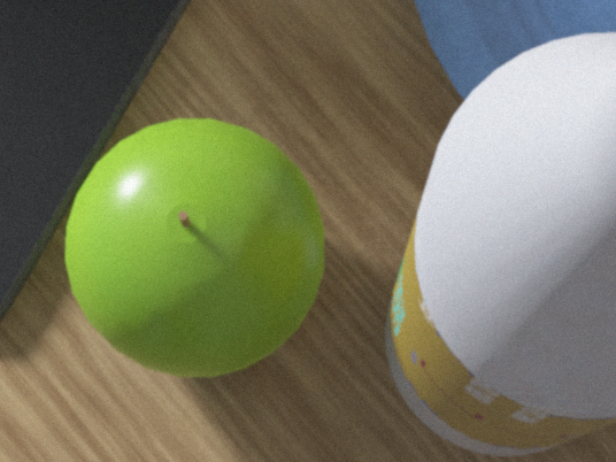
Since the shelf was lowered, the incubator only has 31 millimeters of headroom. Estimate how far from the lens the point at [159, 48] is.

roughly 498 millimeters

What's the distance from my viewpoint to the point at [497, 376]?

roughly 313 millimeters

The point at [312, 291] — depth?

roughly 442 millimeters

